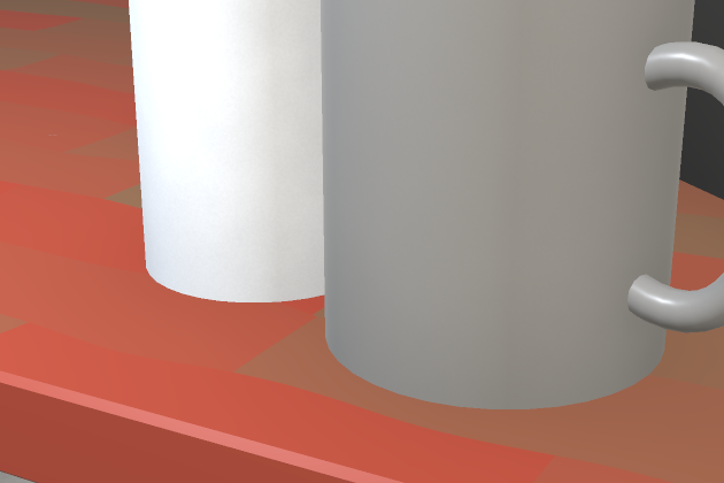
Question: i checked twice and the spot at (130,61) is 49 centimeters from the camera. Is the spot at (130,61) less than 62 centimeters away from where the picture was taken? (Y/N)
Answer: Y.

